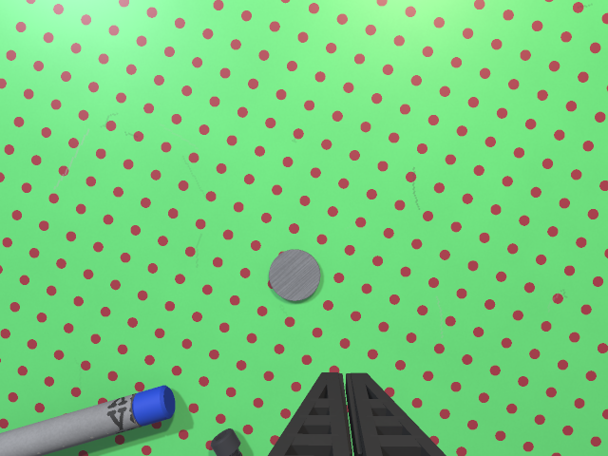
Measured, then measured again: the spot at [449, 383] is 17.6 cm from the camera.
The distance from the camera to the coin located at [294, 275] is 17.4 cm.
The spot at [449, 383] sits 17.6 cm from the camera.
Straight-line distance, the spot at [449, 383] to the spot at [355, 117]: 10.6 cm.
